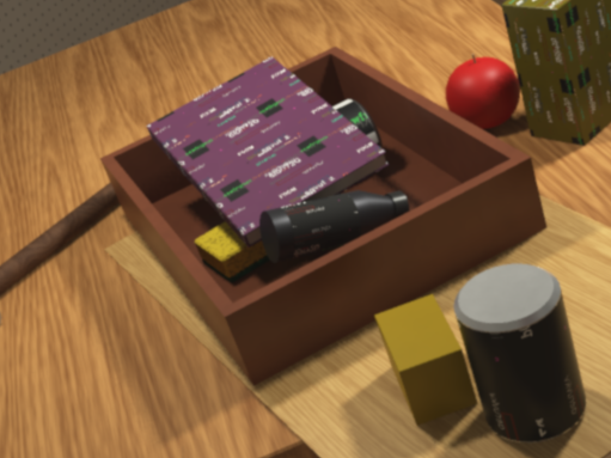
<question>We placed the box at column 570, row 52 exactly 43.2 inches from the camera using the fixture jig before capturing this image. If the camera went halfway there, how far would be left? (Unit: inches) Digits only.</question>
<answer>21.6</answer>
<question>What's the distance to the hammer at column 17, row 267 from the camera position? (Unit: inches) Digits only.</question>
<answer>49.1</answer>
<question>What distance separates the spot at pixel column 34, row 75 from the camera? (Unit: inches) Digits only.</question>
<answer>71</answer>
